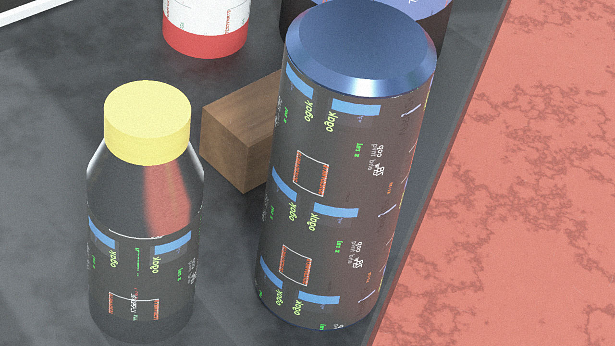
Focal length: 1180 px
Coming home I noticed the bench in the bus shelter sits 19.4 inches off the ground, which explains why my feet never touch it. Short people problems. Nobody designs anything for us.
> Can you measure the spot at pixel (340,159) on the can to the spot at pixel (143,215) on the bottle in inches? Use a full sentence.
Measured in 3D, the distance from the spot at pixel (340,159) on the can to the spot at pixel (143,215) on the bottle is 2.8 inches.
